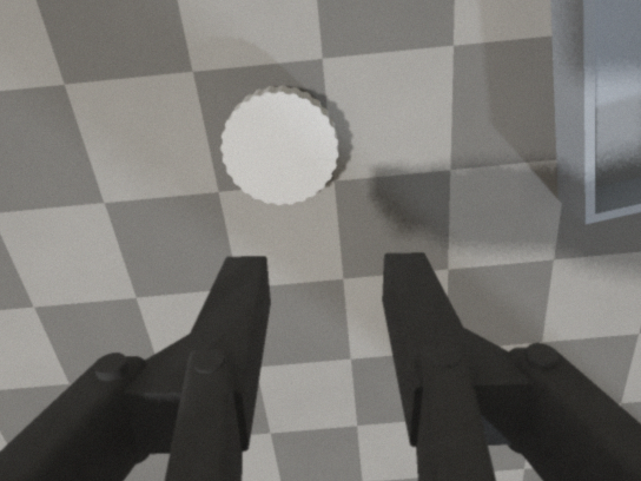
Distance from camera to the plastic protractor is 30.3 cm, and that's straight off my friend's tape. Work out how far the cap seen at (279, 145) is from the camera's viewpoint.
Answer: The cap seen at (279, 145) sits 16.4 cm from the camera.
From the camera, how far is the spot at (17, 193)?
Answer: The spot at (17, 193) has a depth from the camera of 18.4 cm.
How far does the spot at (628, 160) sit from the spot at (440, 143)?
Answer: Taking depth into account, the spot at (440, 143) and the spot at (628, 160) are 7 cm apart.
